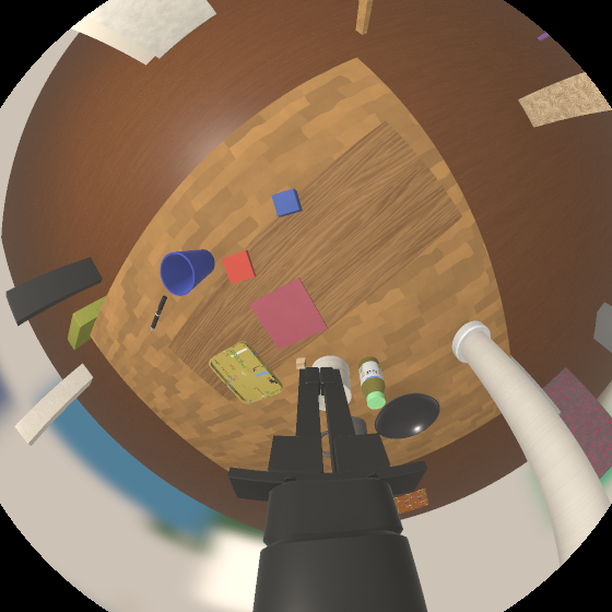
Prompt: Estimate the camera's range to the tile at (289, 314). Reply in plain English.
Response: The tile at (289, 314) sits about 39.5 cm away.

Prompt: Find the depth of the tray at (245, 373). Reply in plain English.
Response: That's 46 cm.

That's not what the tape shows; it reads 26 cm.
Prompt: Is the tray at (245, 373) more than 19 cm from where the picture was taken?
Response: yes

